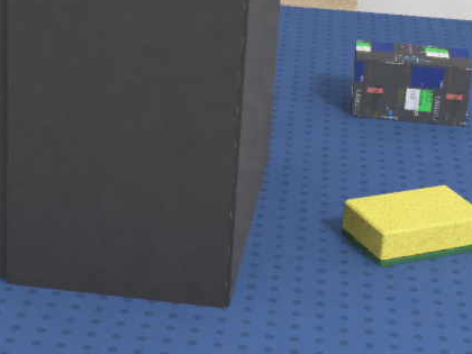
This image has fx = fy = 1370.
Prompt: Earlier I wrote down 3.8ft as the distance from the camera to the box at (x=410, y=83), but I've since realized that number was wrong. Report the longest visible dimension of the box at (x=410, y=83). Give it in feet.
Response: Approximately 0.4ft.

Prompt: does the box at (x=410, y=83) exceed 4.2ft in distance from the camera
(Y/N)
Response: Y.

